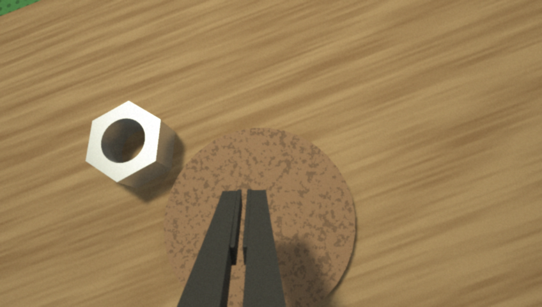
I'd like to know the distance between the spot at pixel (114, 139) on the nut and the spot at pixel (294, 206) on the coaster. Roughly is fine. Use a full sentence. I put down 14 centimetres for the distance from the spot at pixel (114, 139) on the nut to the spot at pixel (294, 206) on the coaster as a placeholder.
As the crow flies, the spot at pixel (114, 139) on the nut to the spot at pixel (294, 206) on the coaster is 11 centimetres.

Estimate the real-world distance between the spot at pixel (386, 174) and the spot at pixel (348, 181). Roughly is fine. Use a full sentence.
Taking depth into account, the spot at pixel (386, 174) and the spot at pixel (348, 181) are 2 centimetres apart.

